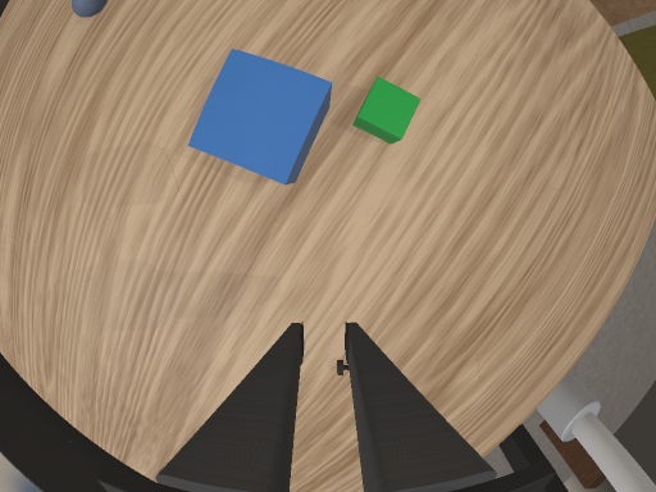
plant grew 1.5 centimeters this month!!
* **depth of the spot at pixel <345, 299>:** 23.5 centimeters
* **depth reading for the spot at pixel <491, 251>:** 22.8 centimeters
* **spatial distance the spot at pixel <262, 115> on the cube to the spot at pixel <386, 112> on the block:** 7.9 centimeters
